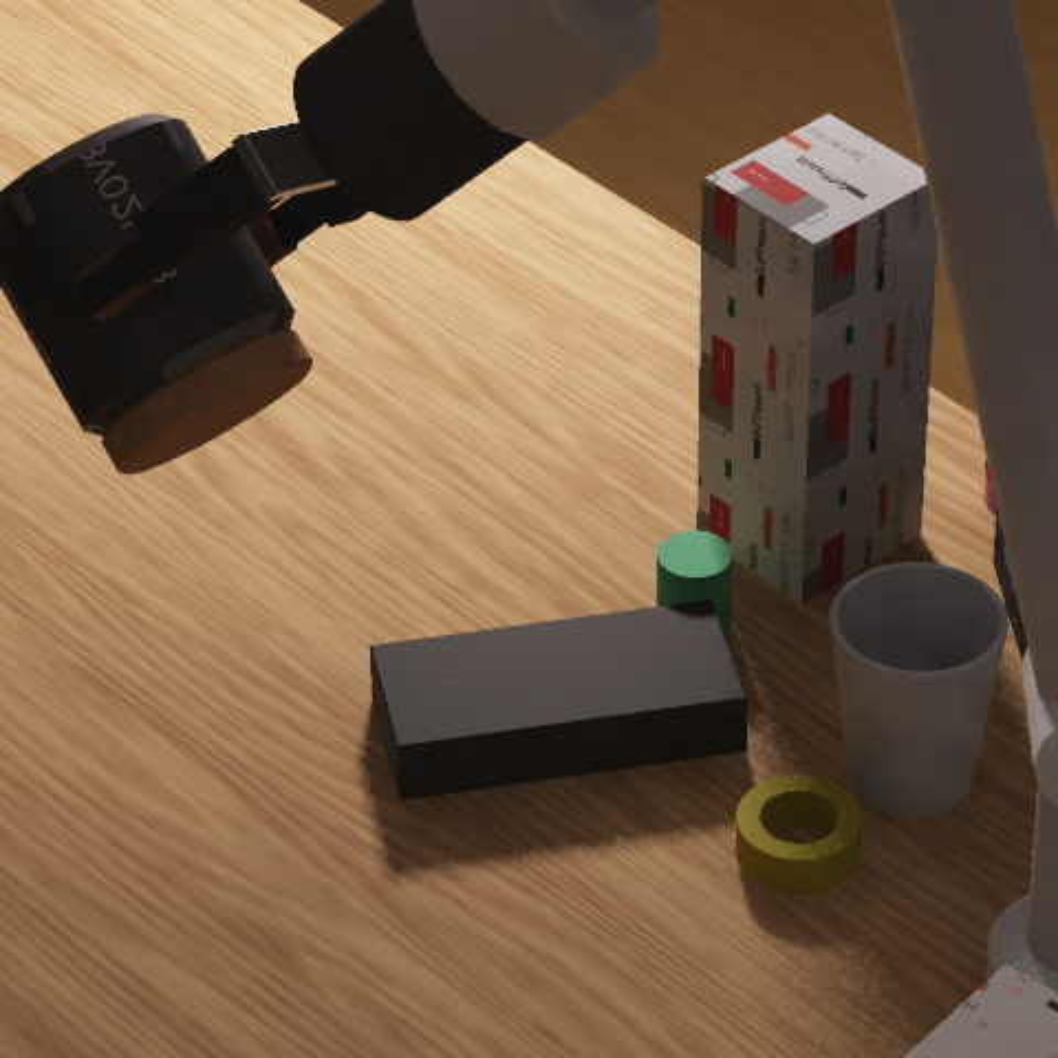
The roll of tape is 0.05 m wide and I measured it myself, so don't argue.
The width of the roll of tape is 0.05 m.
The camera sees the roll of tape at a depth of 1.87 m.
